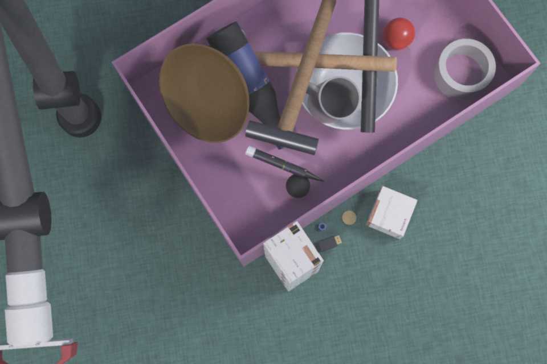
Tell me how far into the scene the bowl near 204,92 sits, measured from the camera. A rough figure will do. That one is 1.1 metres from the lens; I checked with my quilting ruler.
1.1 metres
